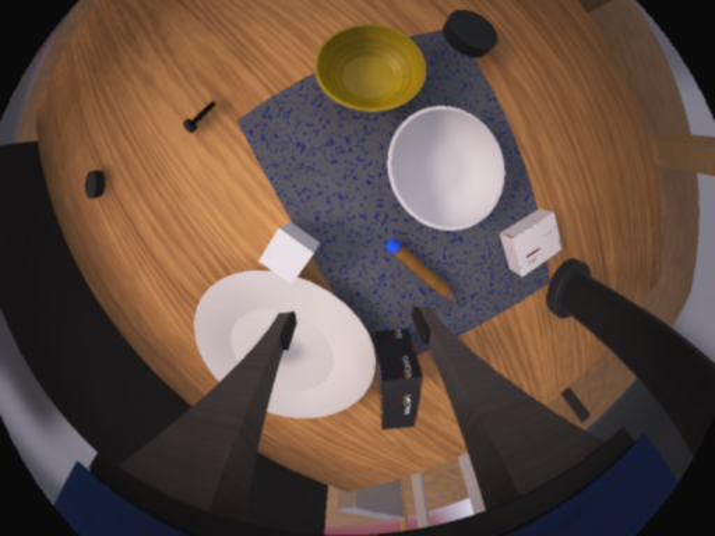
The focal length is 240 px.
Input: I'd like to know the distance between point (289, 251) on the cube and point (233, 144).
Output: 136 millimetres
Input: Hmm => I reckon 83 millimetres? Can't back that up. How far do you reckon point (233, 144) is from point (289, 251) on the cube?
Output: Around 136 millimetres.
